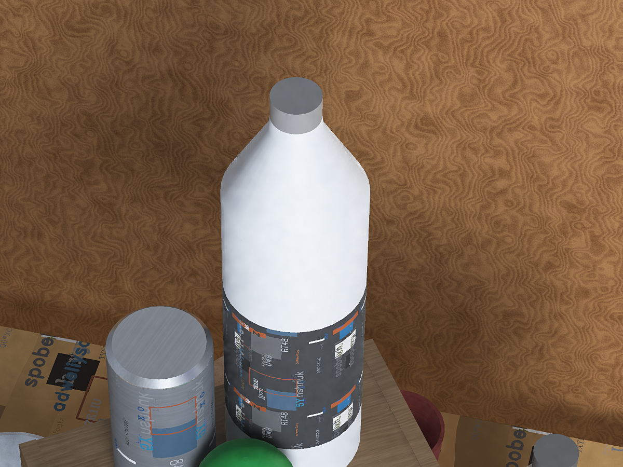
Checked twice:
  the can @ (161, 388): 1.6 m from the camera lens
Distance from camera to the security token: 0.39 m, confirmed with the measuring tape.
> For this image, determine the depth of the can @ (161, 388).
1.6 m
